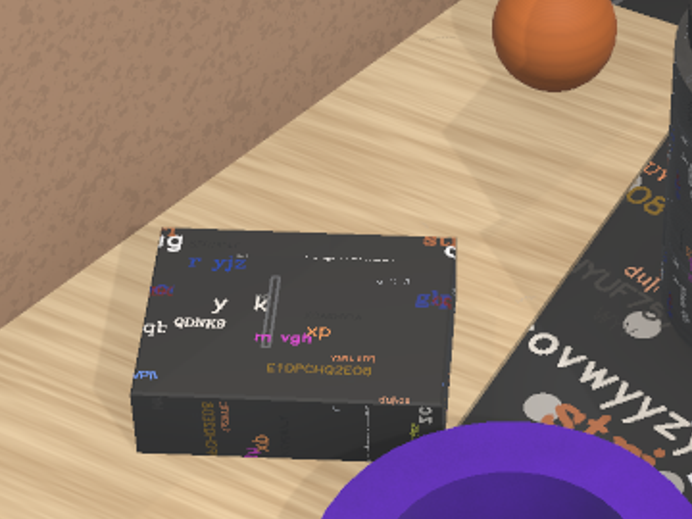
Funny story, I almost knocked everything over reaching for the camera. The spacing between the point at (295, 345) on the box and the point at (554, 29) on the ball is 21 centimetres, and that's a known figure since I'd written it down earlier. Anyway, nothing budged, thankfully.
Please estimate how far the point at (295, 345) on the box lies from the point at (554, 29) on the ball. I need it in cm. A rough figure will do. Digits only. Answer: 21
